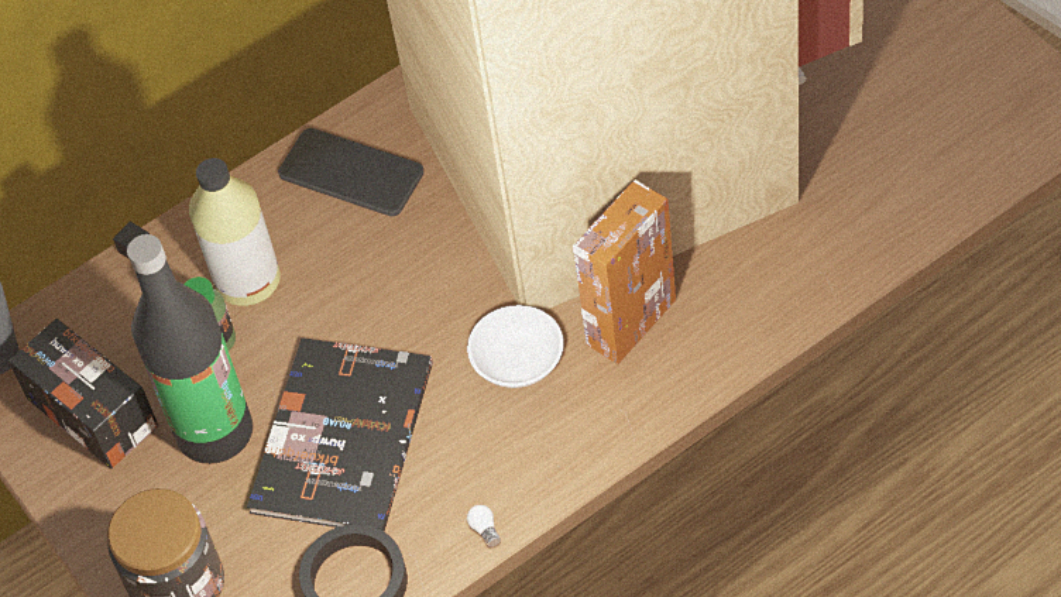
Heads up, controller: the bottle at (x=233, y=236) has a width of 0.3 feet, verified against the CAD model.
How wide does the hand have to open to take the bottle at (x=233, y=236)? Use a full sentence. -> In reality, the bottle at (x=233, y=236) is 0.3 feet wide.
